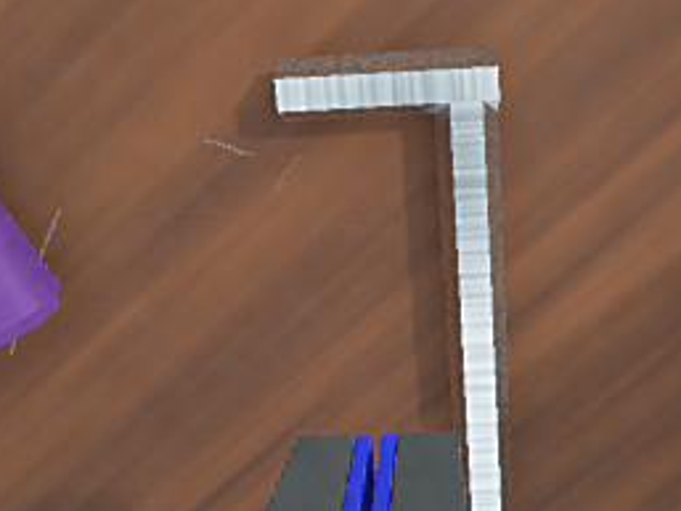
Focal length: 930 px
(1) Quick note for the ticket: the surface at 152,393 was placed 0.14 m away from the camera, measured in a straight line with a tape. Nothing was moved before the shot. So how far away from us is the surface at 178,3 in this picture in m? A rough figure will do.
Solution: around 0.12 m
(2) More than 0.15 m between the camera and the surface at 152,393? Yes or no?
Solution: no
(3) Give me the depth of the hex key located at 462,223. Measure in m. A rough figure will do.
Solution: around 0.12 m
